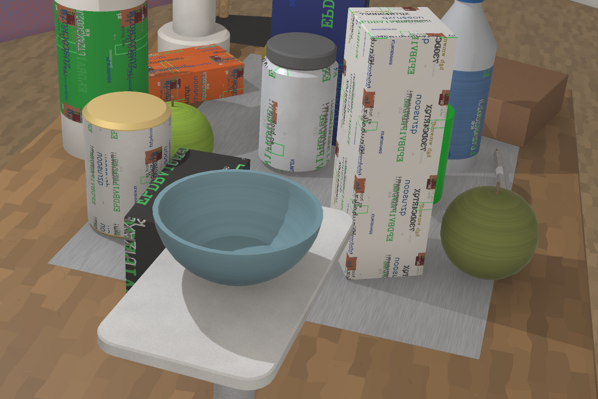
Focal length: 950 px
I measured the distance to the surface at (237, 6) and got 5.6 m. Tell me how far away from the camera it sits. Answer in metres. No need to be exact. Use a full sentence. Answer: The range from the camera to the surface at (237, 6) is 5.6 m.
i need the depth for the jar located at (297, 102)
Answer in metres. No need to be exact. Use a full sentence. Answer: The jar located at (297, 102) is at a depth of 1.22 m.
